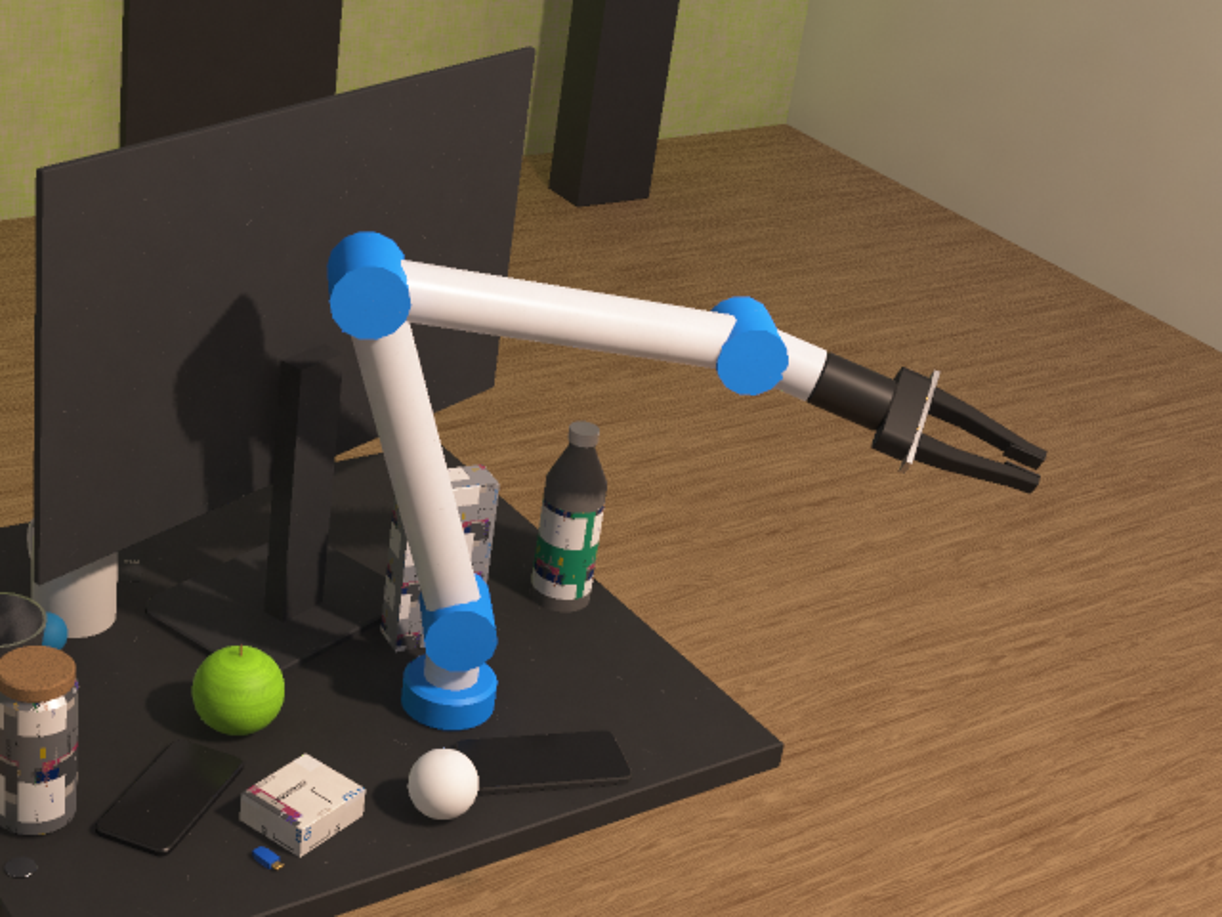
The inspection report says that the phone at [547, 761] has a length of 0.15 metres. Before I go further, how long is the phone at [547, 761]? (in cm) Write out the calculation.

True size ≈ 15.0 cm (as stated)
No estimate is needed, so the answer is 15.0 cm.
